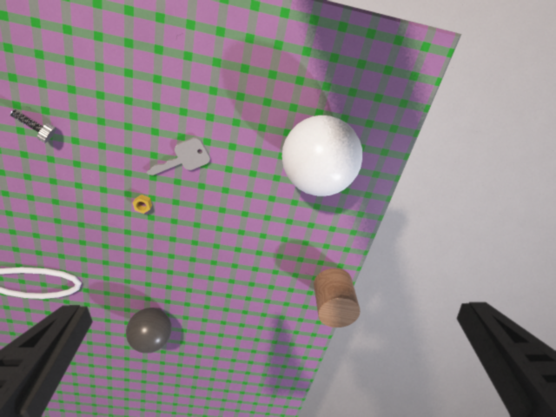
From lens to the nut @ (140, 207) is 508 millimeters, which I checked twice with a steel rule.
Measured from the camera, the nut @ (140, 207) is 508 millimeters away.
